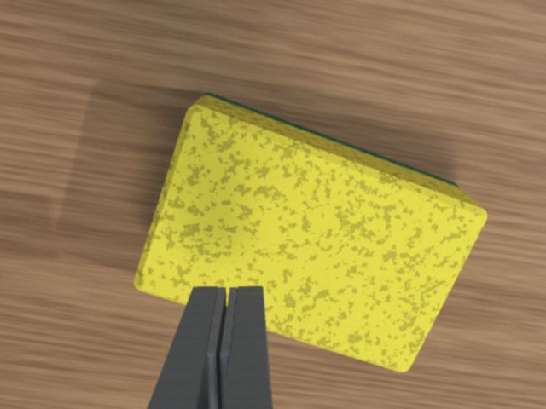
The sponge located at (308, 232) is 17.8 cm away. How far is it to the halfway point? 8.9 cm
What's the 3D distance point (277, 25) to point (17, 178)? 11.3 cm
